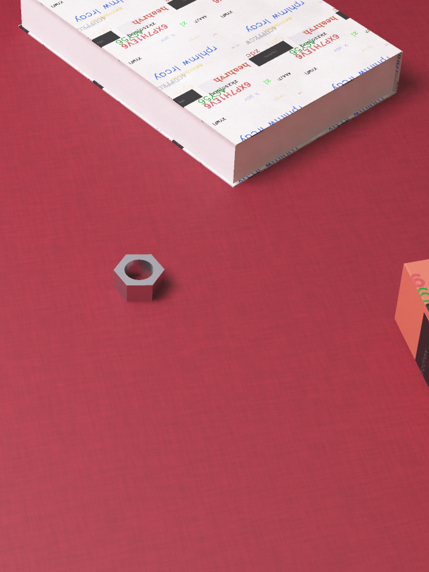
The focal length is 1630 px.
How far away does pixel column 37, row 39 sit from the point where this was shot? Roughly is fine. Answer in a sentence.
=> In camera coordinates, pixel column 37, row 39 has a depth of 44 inches.
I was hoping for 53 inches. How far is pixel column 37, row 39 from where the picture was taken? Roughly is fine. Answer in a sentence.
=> The camera is separated from pixel column 37, row 39 by 44 inches.
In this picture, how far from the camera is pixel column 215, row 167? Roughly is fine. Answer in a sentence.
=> The distance from the camera to pixel column 215, row 167 is 40 inches.
